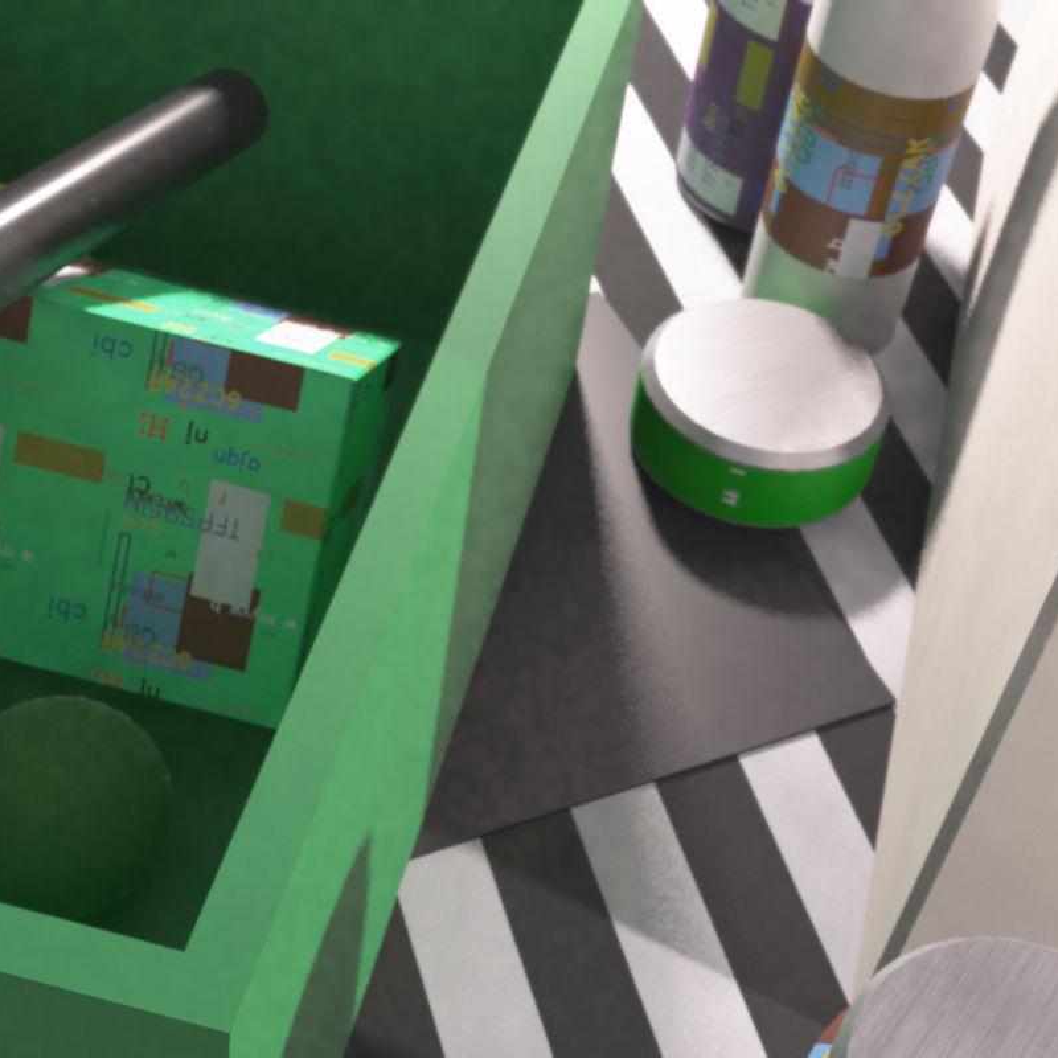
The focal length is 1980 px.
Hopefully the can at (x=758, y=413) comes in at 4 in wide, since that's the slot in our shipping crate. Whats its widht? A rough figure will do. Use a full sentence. The can at (x=758, y=413) measures 3 in across.
